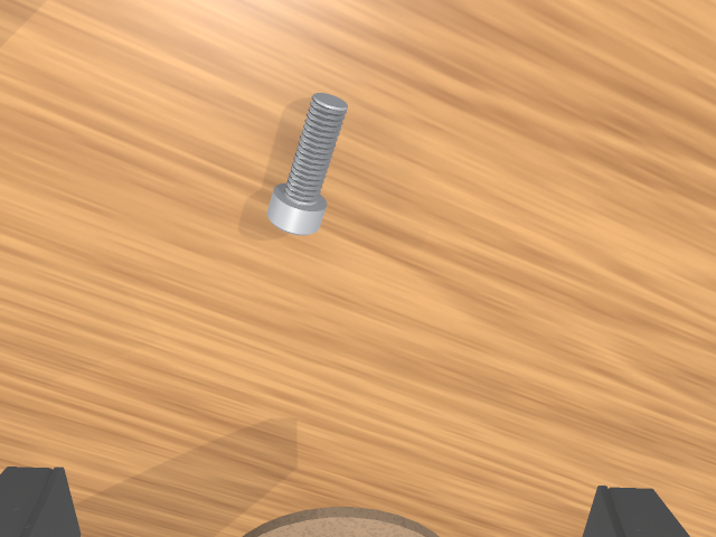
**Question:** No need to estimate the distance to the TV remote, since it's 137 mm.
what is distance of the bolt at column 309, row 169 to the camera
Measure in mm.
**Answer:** 151 mm

